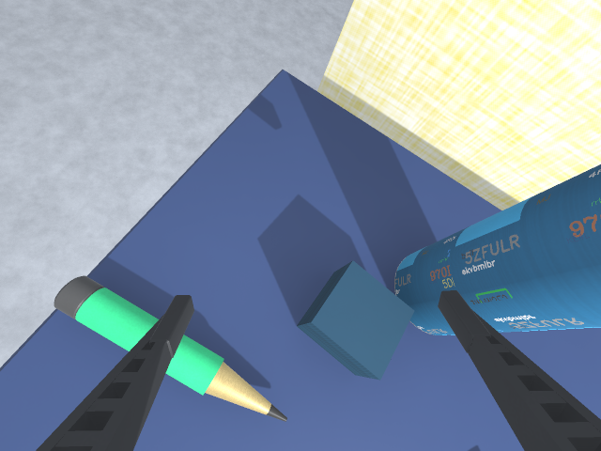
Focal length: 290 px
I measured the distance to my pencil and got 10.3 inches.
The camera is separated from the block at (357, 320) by 5.6 inches.
